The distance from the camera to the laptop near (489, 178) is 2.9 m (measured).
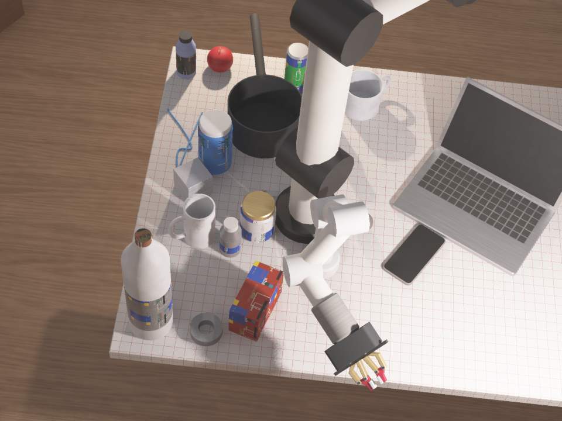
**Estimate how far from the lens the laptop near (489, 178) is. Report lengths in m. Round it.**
It's 2.9 m away.

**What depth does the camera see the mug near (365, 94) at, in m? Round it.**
The camera is 3.1 m from the mug near (365, 94).

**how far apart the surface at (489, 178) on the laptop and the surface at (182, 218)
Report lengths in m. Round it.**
It comes to 0.9 m.

